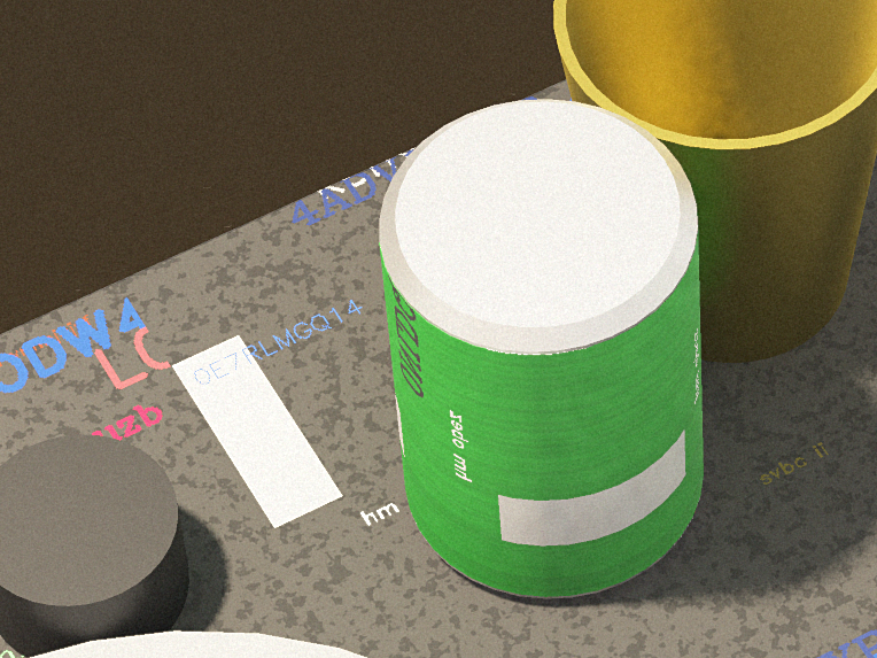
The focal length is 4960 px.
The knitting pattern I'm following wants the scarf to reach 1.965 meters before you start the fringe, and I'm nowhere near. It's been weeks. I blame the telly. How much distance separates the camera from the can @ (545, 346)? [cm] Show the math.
Real size ≈ 7.2 cm
Edges: (392, 355), (699, 342)
Size in the image = √((699 - 392)² + (355 - 342)²) = 307 px
Distance = focal length × real size / size in the image = 4960 × 7.2 / 307 = 116.3 cm
